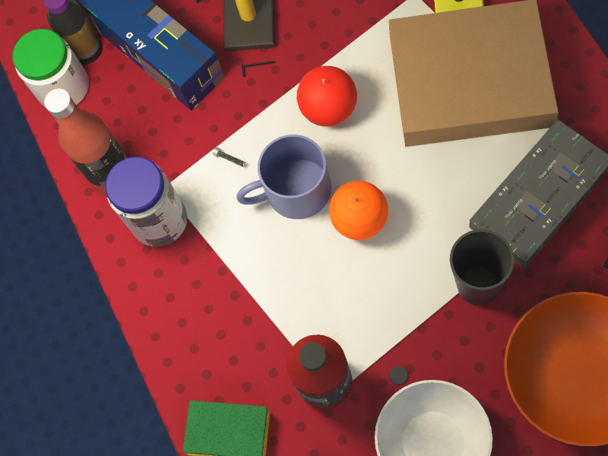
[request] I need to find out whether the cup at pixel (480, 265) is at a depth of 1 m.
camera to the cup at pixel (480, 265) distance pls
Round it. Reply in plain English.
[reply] That's 1.3 m.
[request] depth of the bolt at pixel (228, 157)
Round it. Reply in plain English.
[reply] Roughly 1.4 m.
